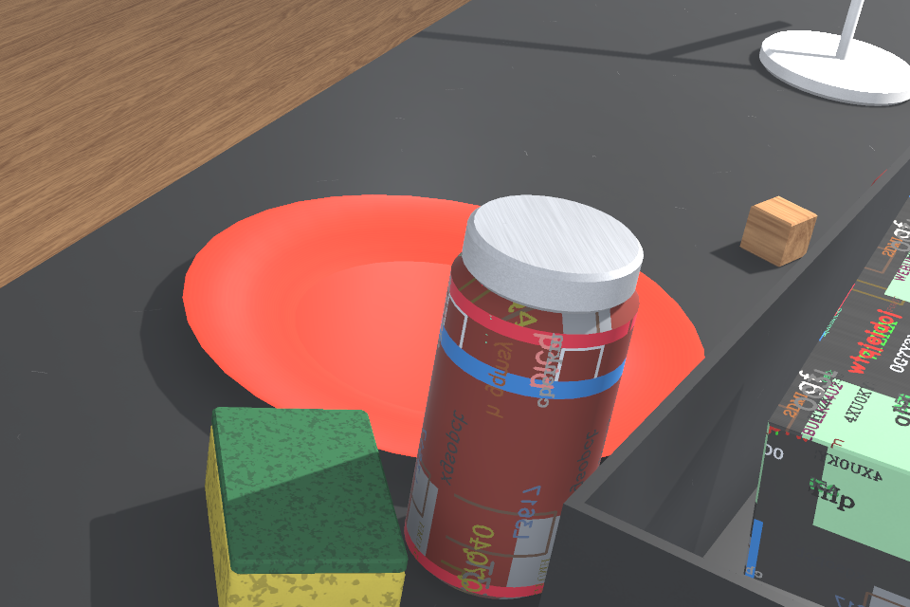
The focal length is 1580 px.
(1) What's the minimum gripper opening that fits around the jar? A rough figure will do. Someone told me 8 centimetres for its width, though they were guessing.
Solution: 6 centimetres
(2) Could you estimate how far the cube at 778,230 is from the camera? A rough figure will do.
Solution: 85 centimetres
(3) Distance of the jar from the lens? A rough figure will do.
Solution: 52 centimetres
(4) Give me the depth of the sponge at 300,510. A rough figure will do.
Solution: 54 centimetres
